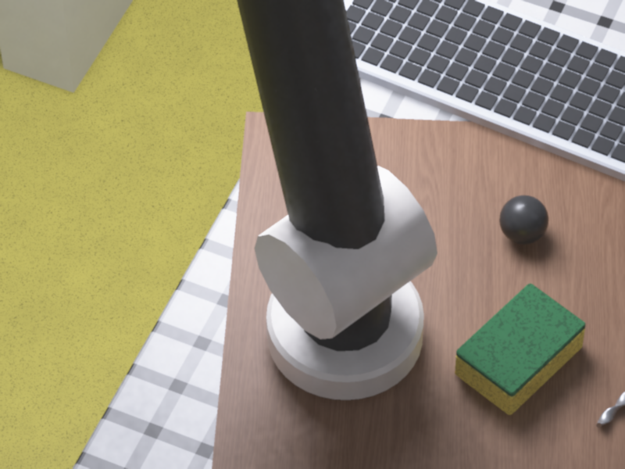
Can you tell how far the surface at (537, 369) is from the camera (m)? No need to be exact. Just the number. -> 2.1
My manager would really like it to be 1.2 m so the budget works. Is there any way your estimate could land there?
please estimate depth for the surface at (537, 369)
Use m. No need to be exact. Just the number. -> 2.1
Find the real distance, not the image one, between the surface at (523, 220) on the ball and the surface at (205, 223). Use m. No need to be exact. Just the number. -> 1.1
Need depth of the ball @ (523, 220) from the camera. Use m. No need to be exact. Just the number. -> 2.2
